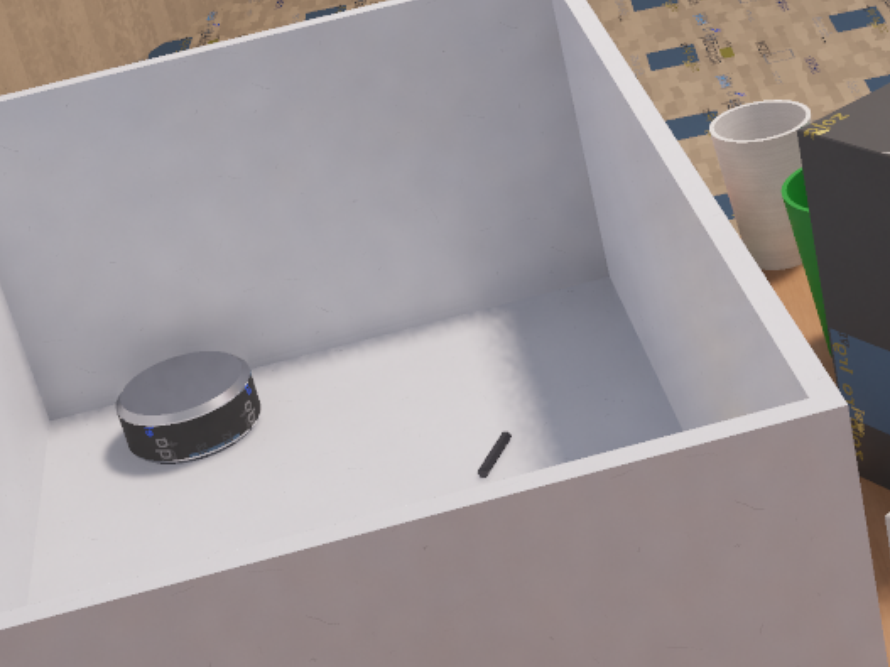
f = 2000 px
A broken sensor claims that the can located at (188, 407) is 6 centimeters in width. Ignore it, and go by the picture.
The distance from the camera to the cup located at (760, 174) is 126 centimeters.
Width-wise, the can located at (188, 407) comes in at 8 centimeters.
